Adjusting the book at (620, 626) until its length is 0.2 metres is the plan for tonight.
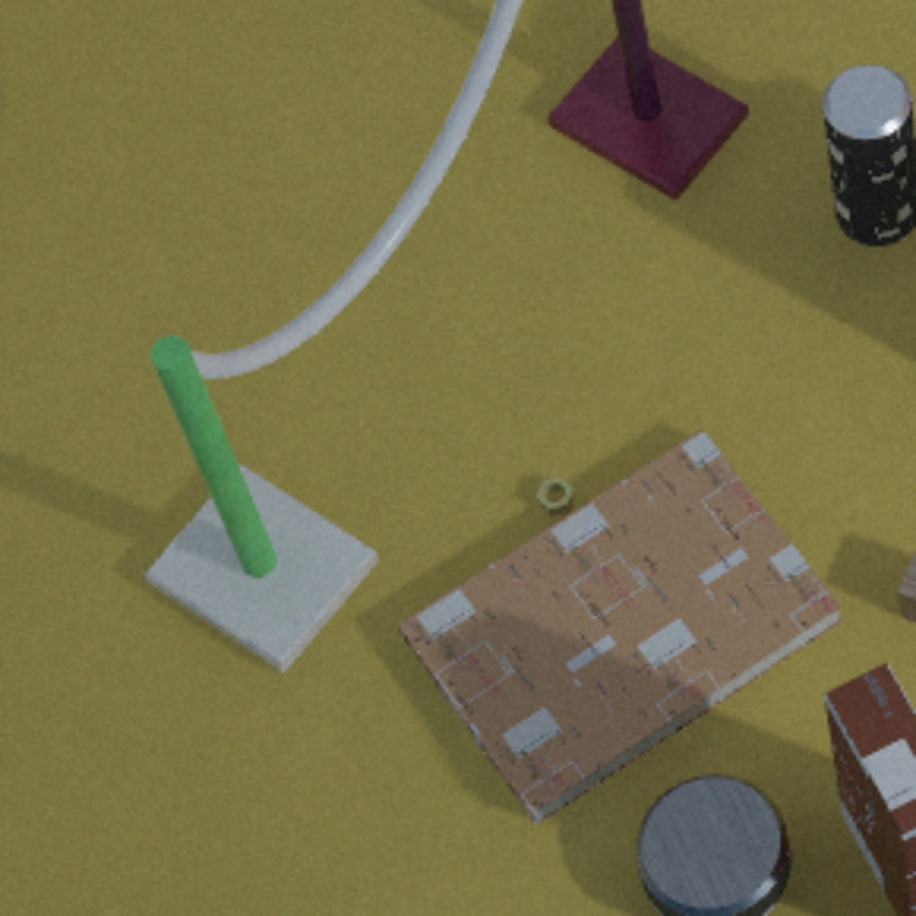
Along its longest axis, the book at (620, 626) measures 0.21 metres.
